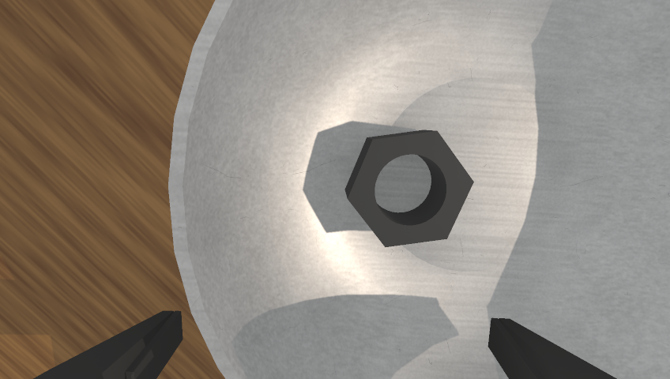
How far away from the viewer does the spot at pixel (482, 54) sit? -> 126 mm
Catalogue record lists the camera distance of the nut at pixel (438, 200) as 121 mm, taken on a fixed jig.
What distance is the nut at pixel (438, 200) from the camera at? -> 121 mm
